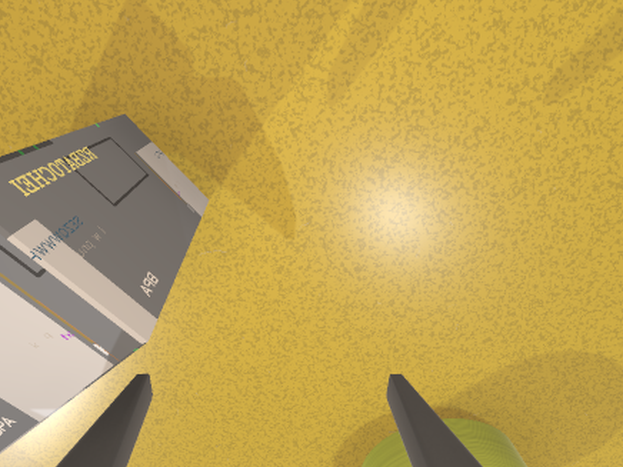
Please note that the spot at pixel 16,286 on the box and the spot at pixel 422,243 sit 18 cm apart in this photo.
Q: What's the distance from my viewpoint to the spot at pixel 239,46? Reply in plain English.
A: The z-distance from the camera to the spot at pixel 239,46 is 15.2 cm.
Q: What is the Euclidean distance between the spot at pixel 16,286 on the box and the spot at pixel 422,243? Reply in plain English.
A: Between the spot at pixel 16,286 on the box and the spot at pixel 422,243, the distance is 18 cm.
